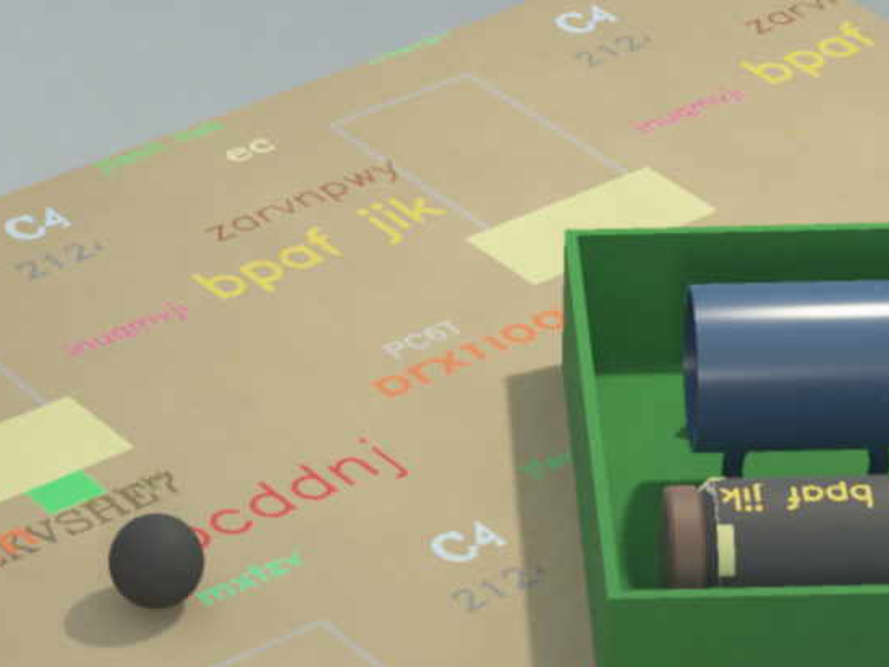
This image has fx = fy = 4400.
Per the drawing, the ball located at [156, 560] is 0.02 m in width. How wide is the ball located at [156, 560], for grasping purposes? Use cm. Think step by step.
True size ≈ 2.0 cm (from the question)
There's nothing to calculate: the width is 2.0 cm.
